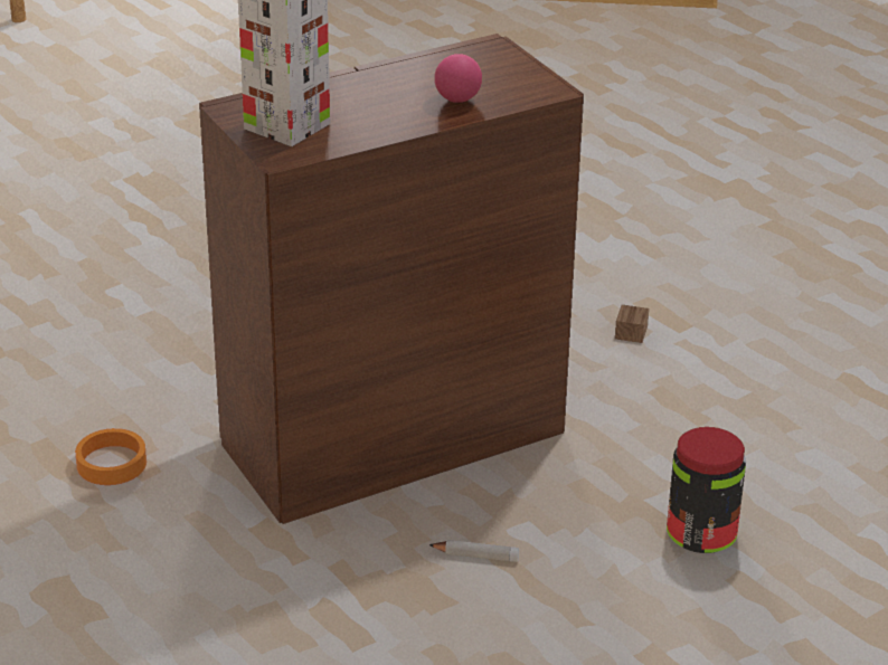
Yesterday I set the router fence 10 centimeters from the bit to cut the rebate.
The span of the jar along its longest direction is 15 centimeters.
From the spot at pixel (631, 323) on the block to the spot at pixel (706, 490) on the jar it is 48 centimeters.
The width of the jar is 8 centimeters.
